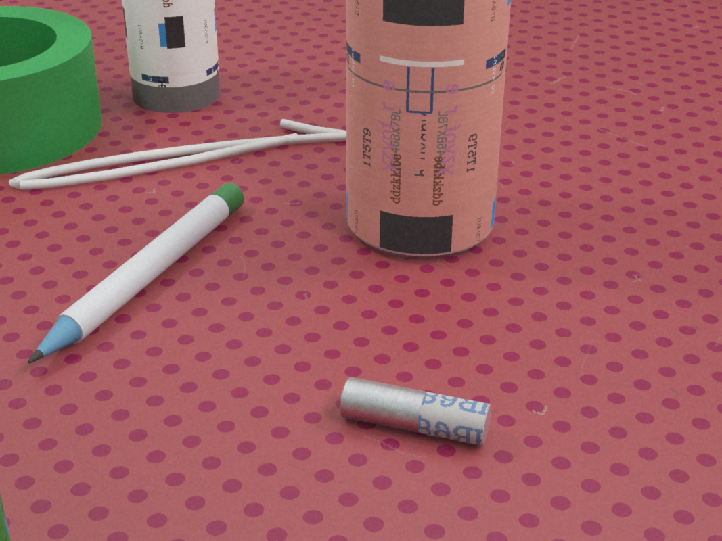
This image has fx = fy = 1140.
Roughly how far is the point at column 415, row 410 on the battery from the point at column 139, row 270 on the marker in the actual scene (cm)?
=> 14 cm
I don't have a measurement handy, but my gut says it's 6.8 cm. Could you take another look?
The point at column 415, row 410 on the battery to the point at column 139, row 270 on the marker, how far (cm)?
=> 14 cm
